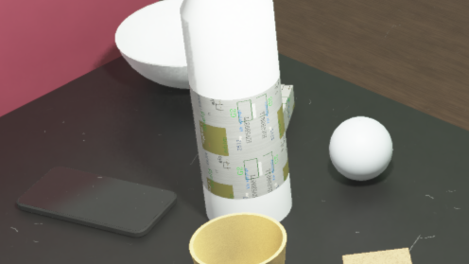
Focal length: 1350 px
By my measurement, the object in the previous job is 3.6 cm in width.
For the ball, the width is 6 cm.
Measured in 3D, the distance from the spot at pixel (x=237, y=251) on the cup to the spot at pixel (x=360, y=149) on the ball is 20 cm.
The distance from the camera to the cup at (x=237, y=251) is 124 cm.
